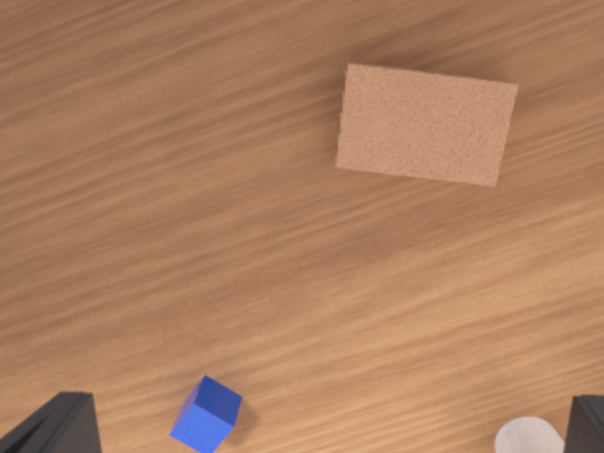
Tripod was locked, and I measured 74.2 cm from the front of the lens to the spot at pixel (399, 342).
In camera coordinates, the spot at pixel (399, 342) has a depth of 74.2 cm.
